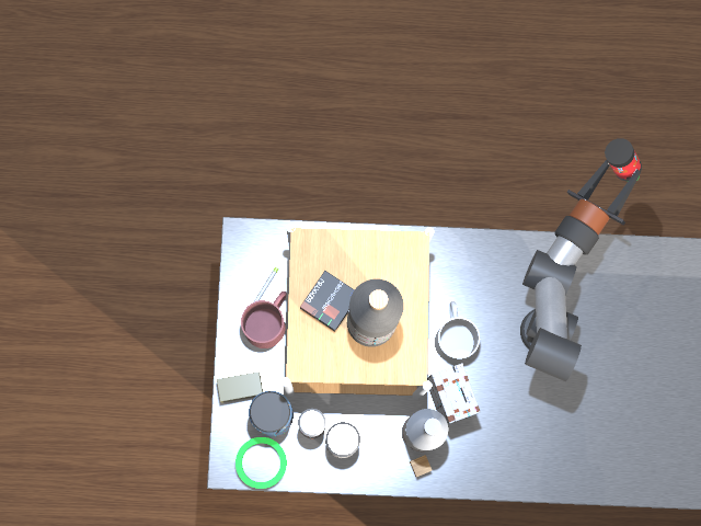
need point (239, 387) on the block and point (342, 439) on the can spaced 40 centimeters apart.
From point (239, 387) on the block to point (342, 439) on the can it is 24 centimeters.
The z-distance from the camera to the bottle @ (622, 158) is 248 centimeters.
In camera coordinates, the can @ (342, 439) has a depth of 256 centimeters.
